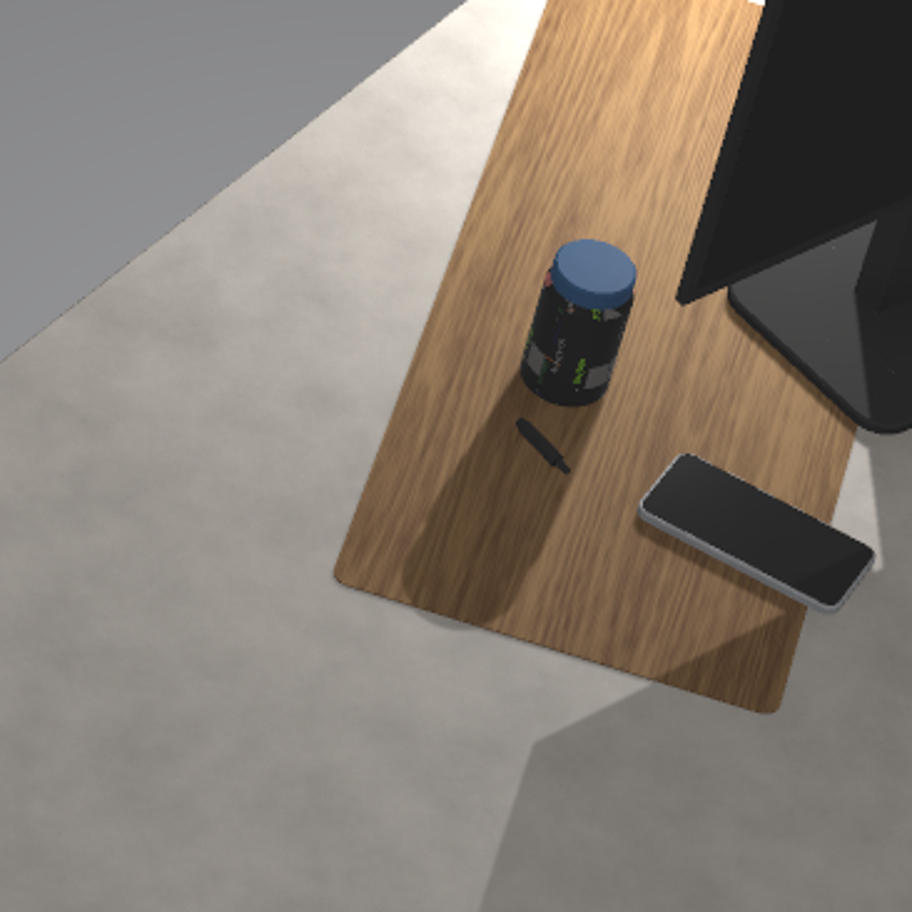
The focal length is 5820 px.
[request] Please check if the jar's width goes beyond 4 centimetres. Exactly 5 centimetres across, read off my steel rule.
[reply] Yes
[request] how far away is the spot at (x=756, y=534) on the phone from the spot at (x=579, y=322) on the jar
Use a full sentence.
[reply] In the real scene, the spot at (x=579, y=322) on the jar and the spot at (x=756, y=534) on the phone are separated by 16 centimetres, point to point.
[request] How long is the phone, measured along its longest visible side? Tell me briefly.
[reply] The longest visible dimension of the phone is 13 centimetres.
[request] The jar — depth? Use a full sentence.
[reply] The jar has a depth from the camera of 333 centimetres.
